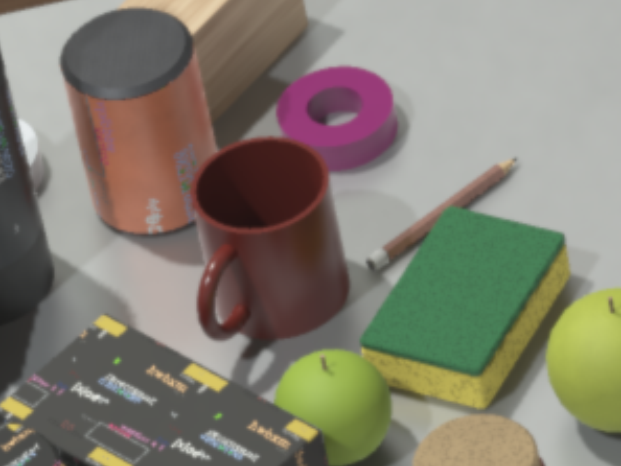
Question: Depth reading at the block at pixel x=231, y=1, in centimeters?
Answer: 315

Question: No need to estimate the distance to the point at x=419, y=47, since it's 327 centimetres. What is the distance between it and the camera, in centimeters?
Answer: 327

